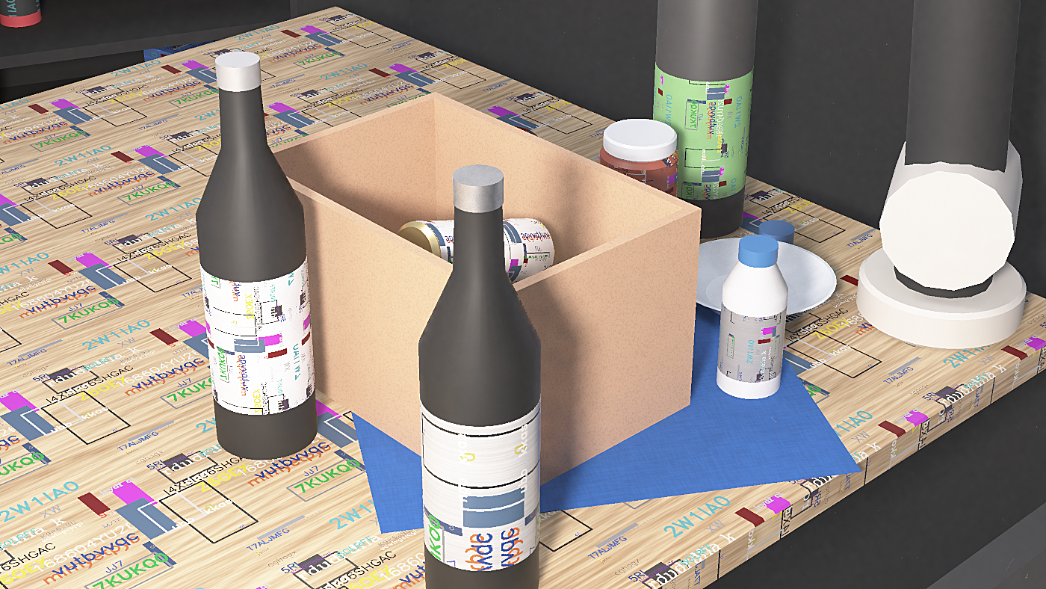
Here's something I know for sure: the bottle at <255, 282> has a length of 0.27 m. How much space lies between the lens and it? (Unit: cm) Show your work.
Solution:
Actual size ~ 27.0 cm (as stated)
Edges: (238, 51), (266, 459)
Apparent size = sqrt((266 - 238)**2 + (459 - 51)**2) = 409 px
Focal length ~ 1760 px
Distance = focal length * actual size / apparent size = 1760 * 27.0 / 409 = 116.2 cm
